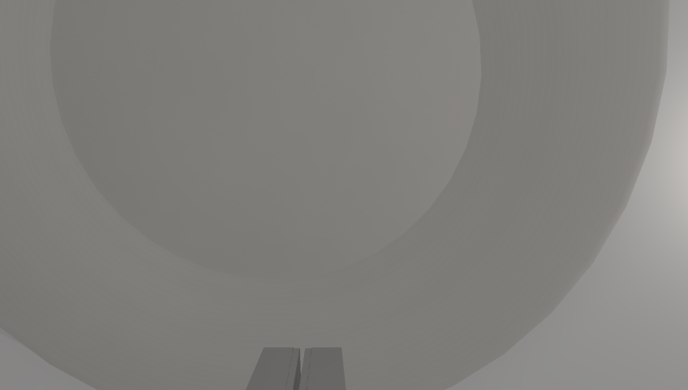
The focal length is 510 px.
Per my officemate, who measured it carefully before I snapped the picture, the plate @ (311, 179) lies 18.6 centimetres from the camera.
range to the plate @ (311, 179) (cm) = 18.6
